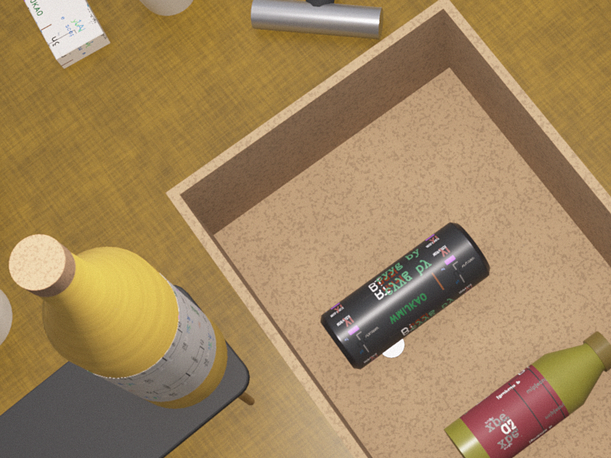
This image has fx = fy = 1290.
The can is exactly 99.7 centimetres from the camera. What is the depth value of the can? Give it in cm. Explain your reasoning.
Distance ≈ 99.7 cm, as given
So the depth is 99.7 cm.
